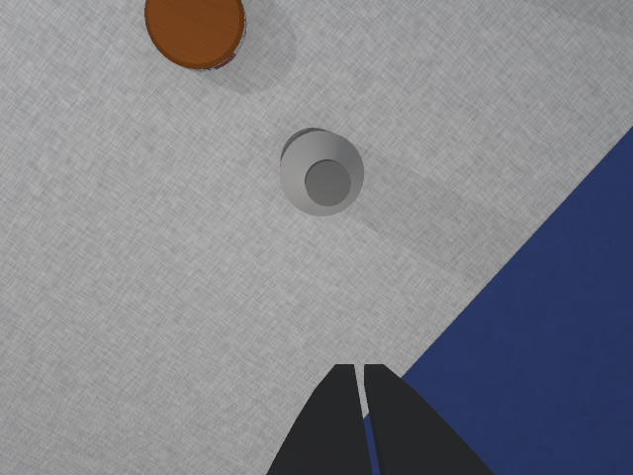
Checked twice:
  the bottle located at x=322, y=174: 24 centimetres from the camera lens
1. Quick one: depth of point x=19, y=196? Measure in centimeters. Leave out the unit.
35.6
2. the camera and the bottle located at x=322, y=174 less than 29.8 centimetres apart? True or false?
true
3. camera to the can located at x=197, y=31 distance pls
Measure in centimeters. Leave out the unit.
31.5
